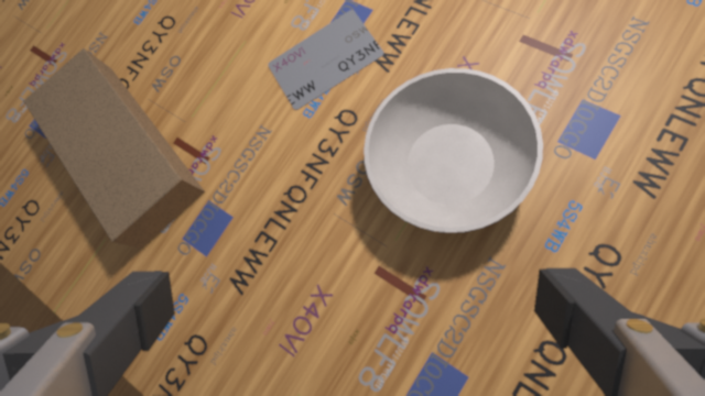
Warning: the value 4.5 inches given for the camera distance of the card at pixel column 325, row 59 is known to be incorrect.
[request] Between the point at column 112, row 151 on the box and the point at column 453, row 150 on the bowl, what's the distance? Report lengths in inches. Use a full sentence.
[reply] From the point at column 112, row 151 on the box to the point at column 453, row 150 on the bowl it is 10.3 inches.
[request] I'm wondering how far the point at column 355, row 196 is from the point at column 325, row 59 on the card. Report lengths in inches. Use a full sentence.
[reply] The straight-line distance between the point at column 325, row 59 on the card and the point at column 355, row 196 is 4.8 inches.
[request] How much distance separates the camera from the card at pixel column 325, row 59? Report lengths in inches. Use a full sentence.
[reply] The distance between the lens and the card at pixel column 325, row 59 is 14.5 inches.
